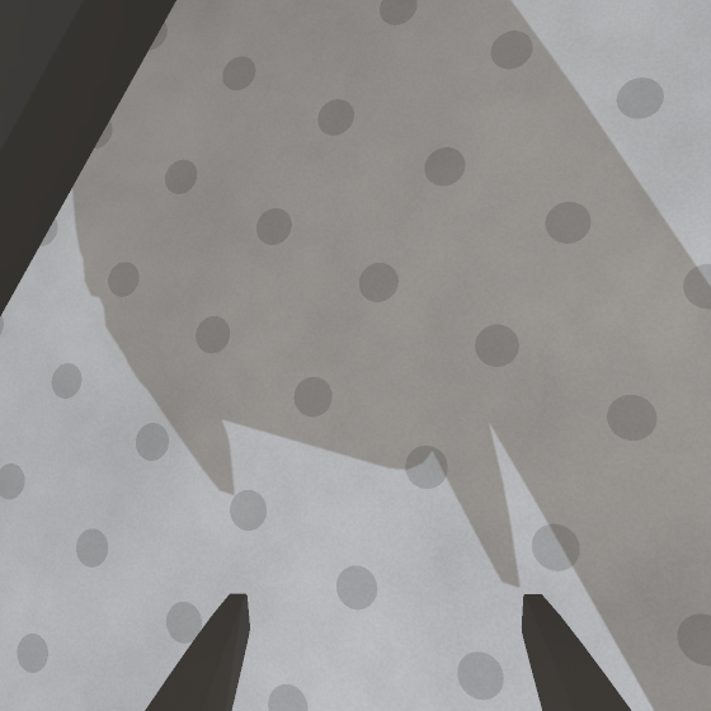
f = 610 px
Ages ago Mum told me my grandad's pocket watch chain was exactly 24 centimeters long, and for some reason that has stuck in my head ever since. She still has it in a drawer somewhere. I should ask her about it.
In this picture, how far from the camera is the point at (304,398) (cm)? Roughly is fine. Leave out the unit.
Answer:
18
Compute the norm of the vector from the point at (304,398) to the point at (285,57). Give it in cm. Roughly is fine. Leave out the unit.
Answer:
11
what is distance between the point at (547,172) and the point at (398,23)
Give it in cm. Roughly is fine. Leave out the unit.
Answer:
7
